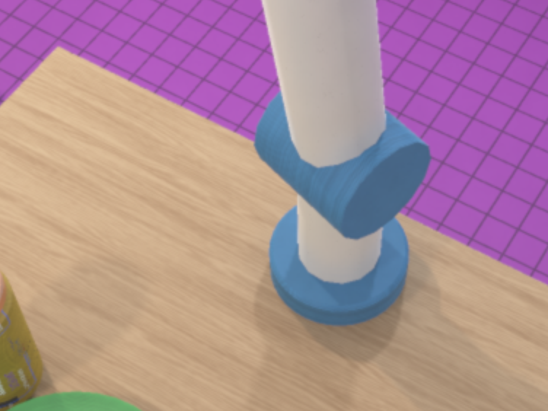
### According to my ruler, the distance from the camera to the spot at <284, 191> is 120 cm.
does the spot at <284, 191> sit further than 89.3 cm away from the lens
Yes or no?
yes

